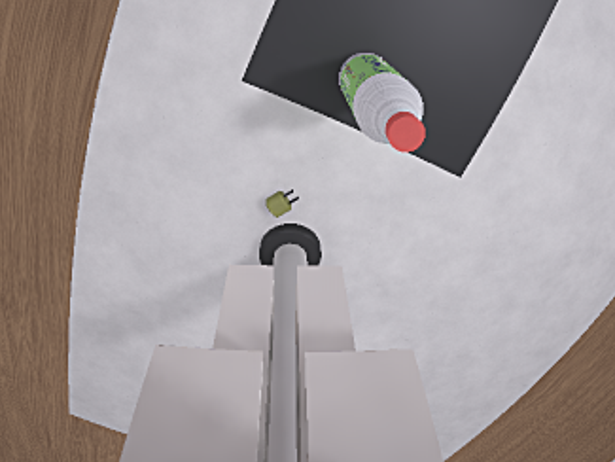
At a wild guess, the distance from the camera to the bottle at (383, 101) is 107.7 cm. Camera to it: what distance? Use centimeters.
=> 33.8
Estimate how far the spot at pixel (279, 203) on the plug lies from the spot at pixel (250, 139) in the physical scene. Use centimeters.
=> 9.2
